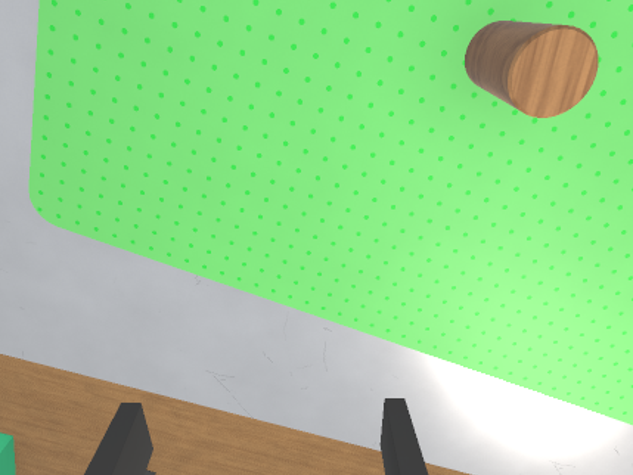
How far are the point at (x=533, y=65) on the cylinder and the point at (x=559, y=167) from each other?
0.098 m
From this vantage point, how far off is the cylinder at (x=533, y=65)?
0.156 m
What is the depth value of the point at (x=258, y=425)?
1.449 m
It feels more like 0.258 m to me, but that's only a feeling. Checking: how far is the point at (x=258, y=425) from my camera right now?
1.449 m
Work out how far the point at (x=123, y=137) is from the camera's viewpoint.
0.242 m
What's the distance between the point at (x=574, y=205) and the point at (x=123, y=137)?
0.238 m
